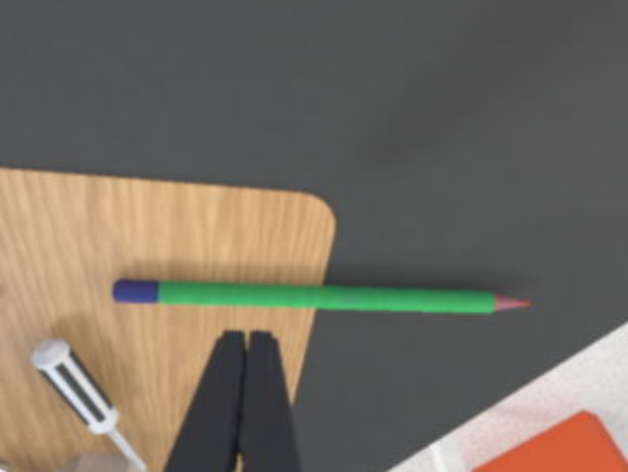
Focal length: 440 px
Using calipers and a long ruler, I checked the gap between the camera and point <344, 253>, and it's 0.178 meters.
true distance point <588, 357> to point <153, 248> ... 2.668 meters
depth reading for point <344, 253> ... 0.178 meters
